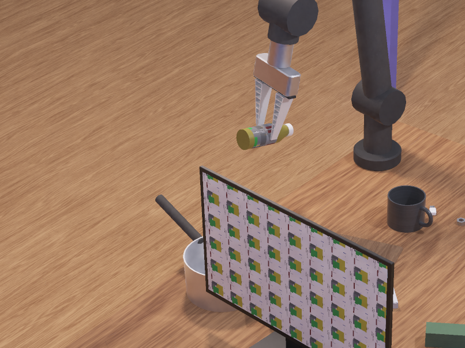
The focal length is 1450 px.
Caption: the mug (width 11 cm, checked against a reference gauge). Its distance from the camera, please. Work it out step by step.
Actual span ≈ 11.0 cm (from the question)
Endpoints: (387, 209), (427, 209)
Span in the image = 427 − 387 = 40 px
Depth = focal length × actual span / span in the image = 1450 × 11.0 / 40 = 398.8 cm
